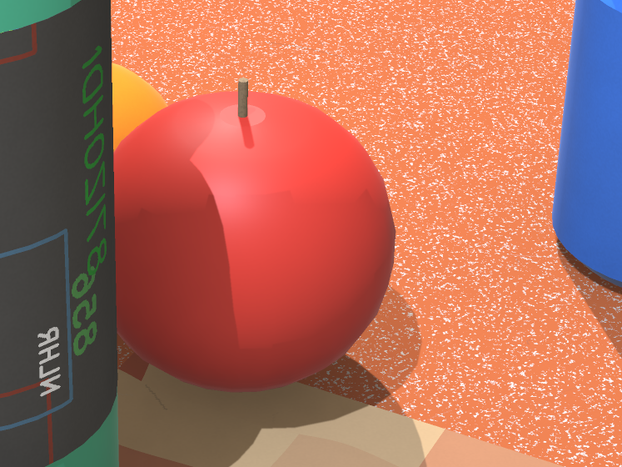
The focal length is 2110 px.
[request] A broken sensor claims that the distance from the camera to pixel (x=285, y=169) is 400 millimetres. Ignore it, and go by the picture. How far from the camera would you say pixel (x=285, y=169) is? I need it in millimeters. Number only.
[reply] 526
